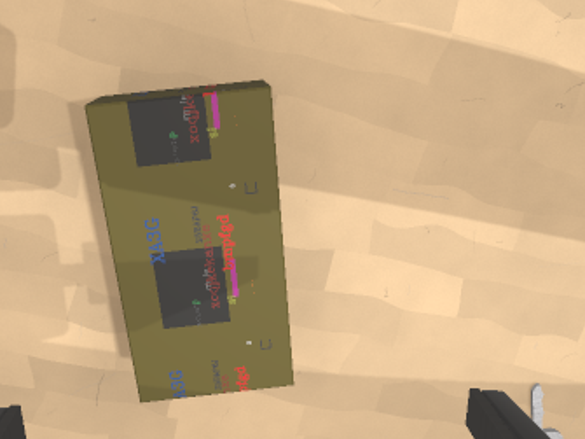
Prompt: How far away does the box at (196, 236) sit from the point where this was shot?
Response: Approx. 20.9 centimetres.

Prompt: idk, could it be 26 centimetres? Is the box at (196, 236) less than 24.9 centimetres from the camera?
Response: Yes.

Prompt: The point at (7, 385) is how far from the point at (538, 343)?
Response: Approx. 25 centimetres.

